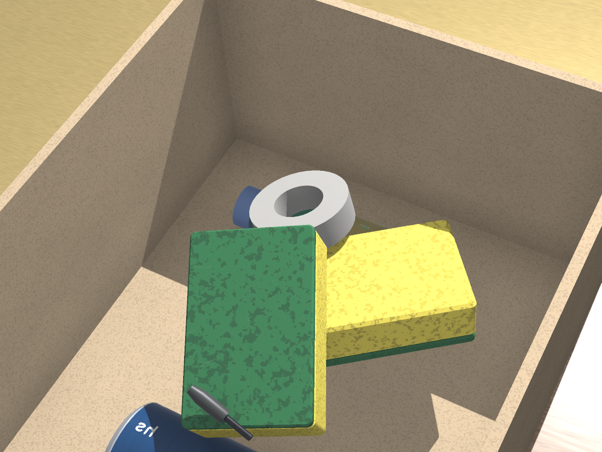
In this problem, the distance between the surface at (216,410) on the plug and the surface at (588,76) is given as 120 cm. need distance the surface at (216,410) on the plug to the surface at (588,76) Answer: 120 cm
